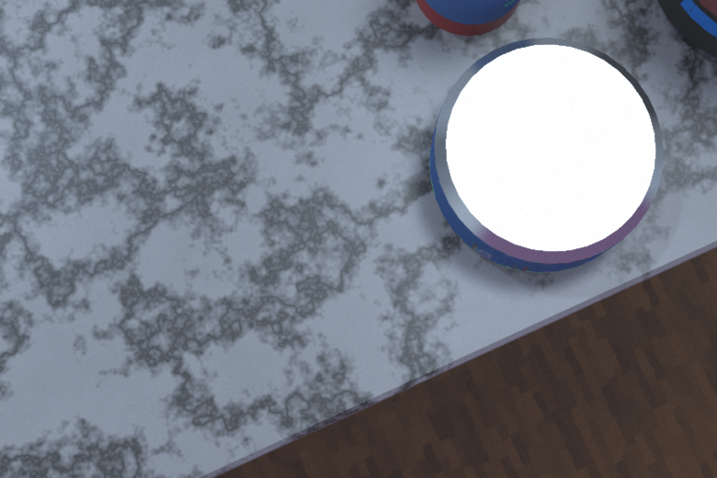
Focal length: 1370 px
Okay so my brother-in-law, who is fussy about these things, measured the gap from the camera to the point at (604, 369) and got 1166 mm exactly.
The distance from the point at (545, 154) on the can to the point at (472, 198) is 28 mm.
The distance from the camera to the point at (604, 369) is 1166 mm.
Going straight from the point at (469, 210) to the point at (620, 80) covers 67 mm.
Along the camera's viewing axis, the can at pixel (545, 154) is 448 mm out.
